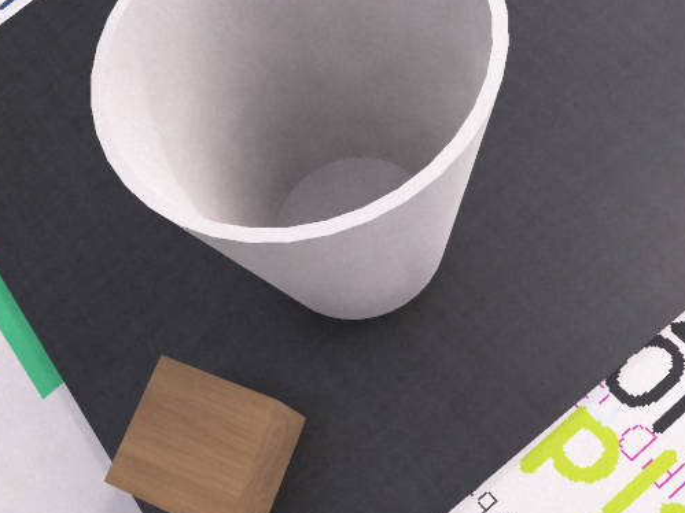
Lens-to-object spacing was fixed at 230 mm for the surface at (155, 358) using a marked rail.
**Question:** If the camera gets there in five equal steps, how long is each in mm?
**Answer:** 46 mm.

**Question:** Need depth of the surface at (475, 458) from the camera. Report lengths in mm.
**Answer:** Approximately 203 mm.

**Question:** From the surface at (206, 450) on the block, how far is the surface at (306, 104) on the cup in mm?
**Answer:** Approximately 110 mm.

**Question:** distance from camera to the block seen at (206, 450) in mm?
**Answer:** Approximately 178 mm.

